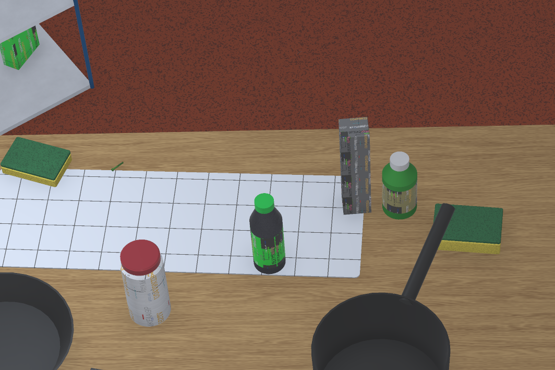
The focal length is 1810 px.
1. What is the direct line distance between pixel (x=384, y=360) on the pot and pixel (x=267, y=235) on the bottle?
About 0.26 m
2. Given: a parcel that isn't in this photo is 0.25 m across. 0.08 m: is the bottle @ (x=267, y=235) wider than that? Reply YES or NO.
NO
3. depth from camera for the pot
About 2.72 m
